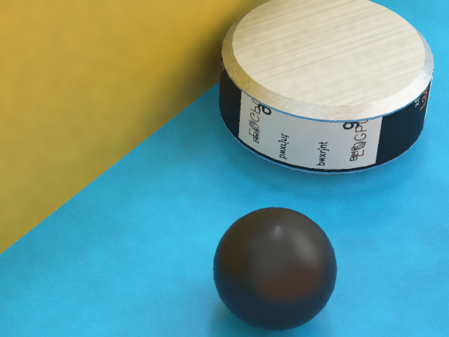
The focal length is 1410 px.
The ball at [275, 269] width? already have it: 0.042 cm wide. Roughly 0.042 meters. The 0.042 cm figure must have the wrong number or unit.
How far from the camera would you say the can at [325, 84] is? 0.544 meters.
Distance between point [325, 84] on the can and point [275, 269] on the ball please 0.106 meters.
